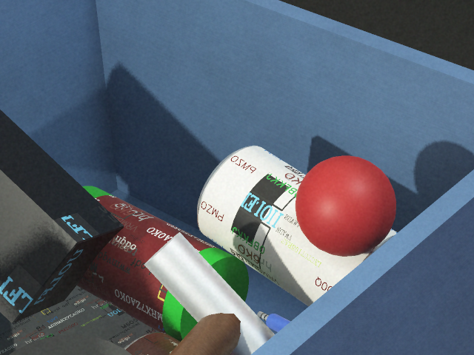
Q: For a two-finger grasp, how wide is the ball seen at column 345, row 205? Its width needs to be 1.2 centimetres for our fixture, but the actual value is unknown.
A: 5.6 centimetres.
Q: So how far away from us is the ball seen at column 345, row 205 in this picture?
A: 68.9 centimetres.
